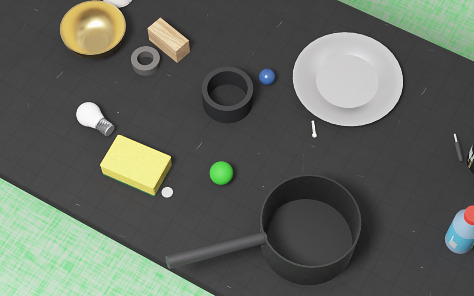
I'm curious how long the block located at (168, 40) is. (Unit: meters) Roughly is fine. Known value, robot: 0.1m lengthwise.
0.1m
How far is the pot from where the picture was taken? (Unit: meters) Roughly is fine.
Approx. 1.9m
